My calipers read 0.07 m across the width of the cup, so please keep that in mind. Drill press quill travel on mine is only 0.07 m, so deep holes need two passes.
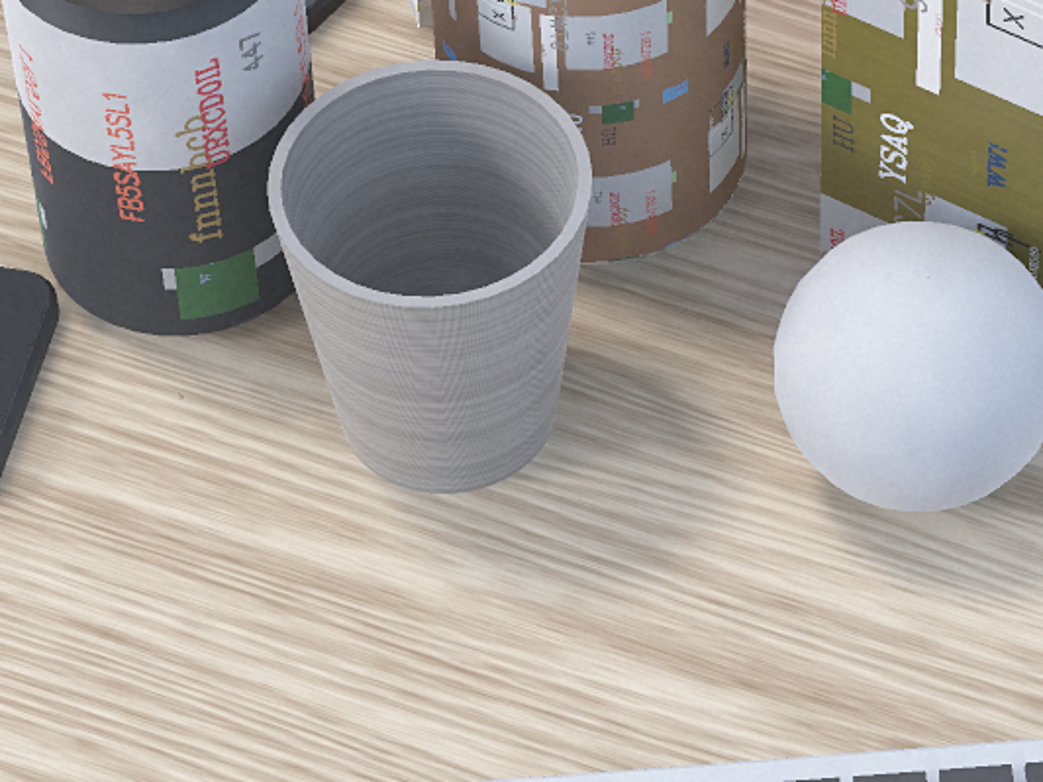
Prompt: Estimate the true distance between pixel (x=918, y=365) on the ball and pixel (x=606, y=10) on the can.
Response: about 0.11 m

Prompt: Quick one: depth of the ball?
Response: about 1.26 m

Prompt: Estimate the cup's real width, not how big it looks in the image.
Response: 0.07 m

